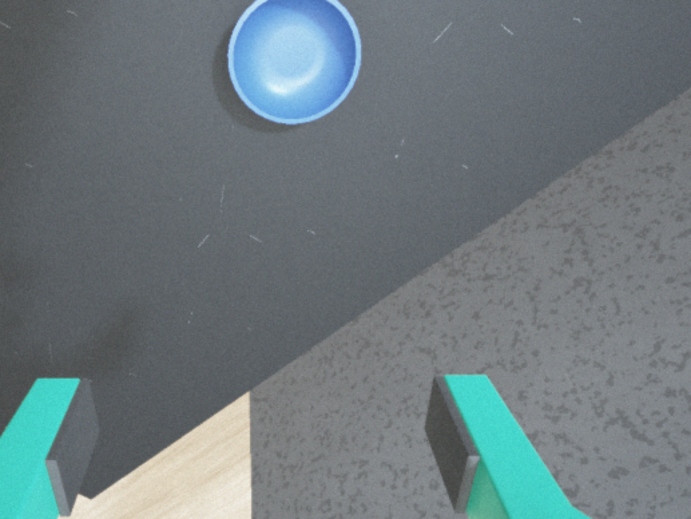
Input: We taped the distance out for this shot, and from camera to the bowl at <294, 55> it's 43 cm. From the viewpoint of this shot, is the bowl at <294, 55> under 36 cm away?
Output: no
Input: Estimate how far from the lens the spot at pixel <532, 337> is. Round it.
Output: 91 cm
